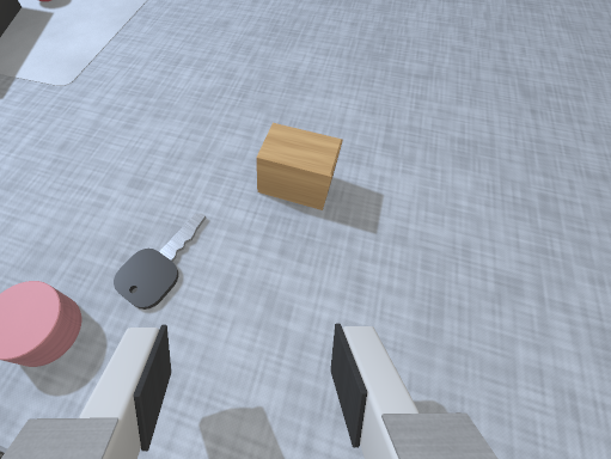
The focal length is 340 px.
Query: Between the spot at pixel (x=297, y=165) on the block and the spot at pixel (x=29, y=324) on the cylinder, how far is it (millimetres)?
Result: ~139 millimeters.
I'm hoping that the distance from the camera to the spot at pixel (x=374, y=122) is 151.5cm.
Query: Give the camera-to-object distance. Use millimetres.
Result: ~238 millimeters.
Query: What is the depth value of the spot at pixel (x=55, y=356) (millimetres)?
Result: ~139 millimeters.
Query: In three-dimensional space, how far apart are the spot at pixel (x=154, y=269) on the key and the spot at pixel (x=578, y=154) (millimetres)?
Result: ~269 millimeters.
